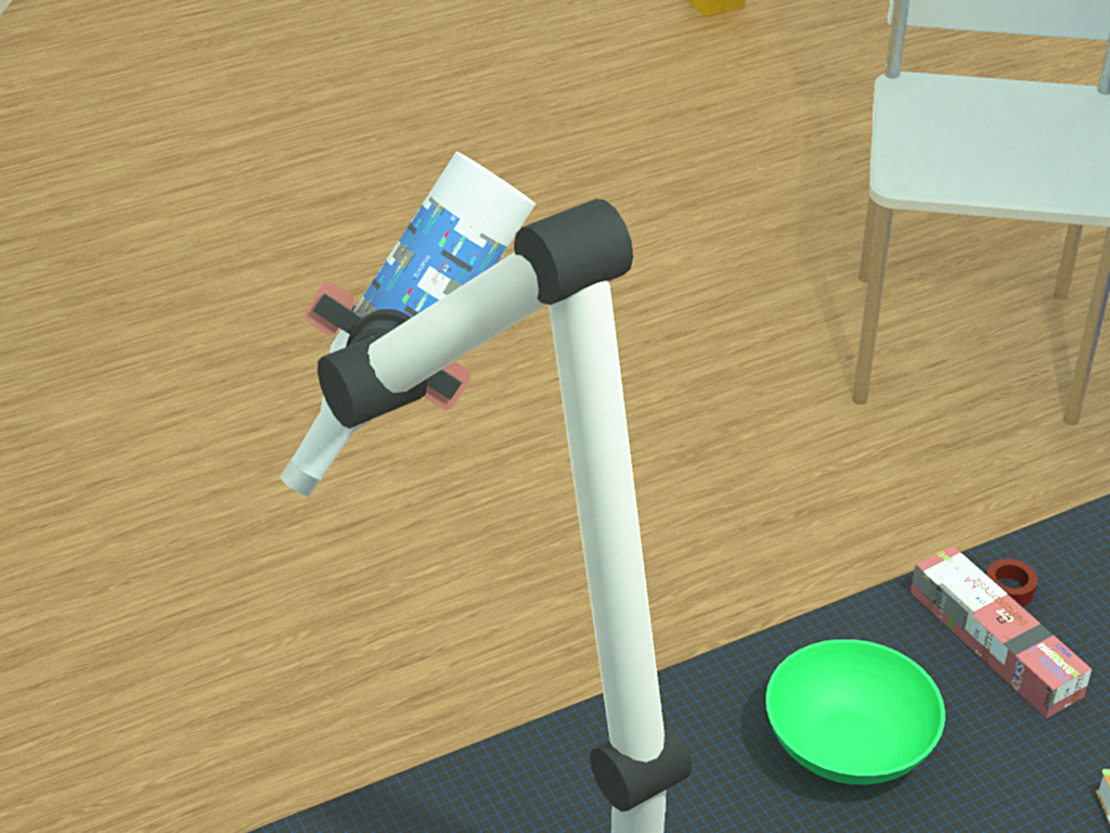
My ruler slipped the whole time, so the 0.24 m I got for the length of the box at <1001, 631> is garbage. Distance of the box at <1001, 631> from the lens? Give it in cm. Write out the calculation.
Real size ~ 19.2 cm
Endpoints: (924, 559), (1076, 700)
Size in pixels = sqrt((1076 - 924)**2 + (700 - 559)**2) = 207 px
Focal length ~ 1870 px
Depth = focal length * real size / size in pixels = 1870 * 19.2 / 207 = 173.4 cm
